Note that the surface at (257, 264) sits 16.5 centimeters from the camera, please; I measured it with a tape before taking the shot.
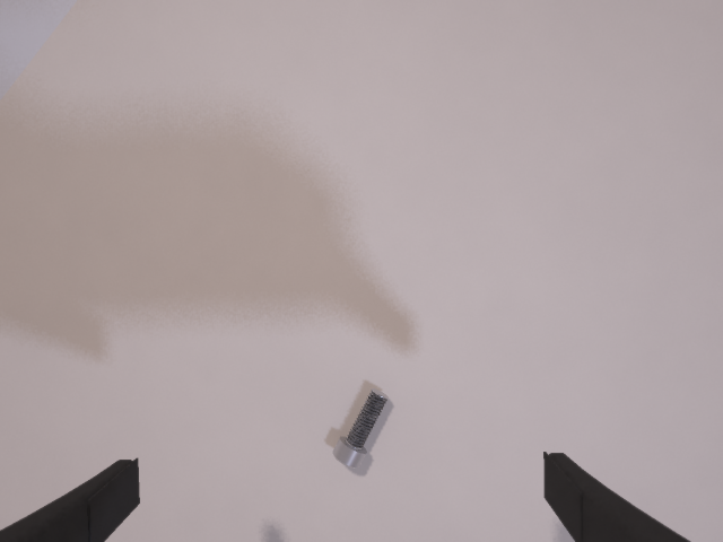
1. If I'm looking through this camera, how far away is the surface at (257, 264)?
Seen from the camera, the surface at (257, 264) lies at a depth of 16.5 centimeters.
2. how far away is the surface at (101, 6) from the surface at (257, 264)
The segment joining the surface at (257, 264) and the surface at (101, 6) has a length of 9.3 centimeters.
